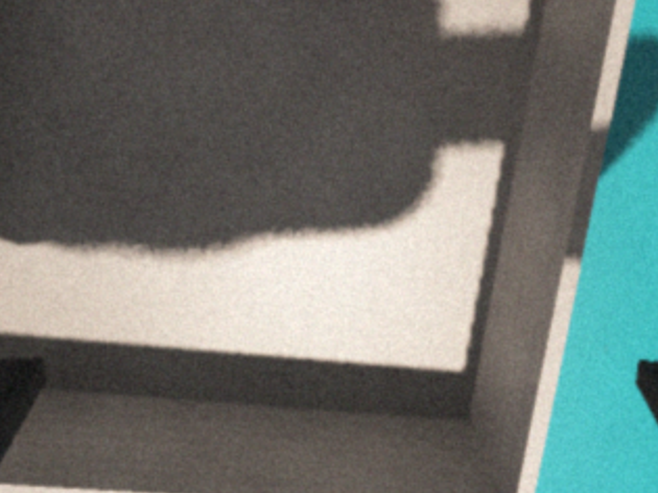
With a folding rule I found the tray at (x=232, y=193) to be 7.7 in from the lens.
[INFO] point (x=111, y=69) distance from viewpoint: 7.3 in
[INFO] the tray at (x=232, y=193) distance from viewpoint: 7.7 in
